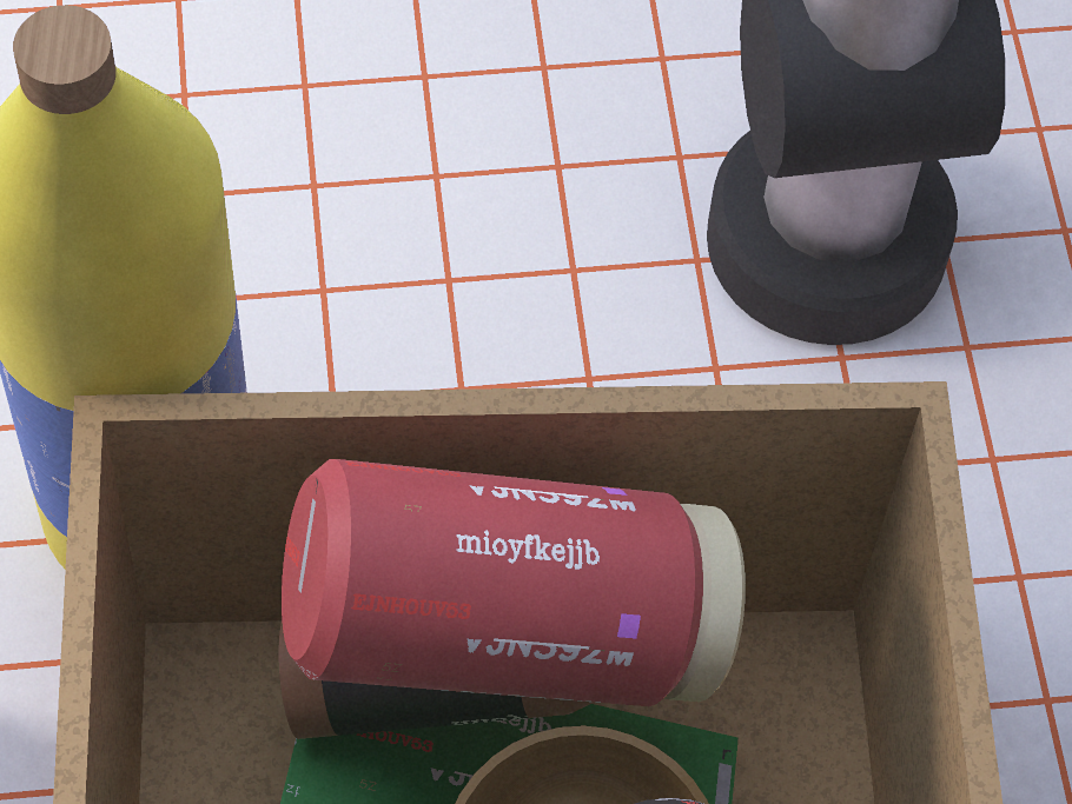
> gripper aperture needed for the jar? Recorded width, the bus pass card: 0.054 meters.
0.071 meters
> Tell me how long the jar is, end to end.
0.154 meters
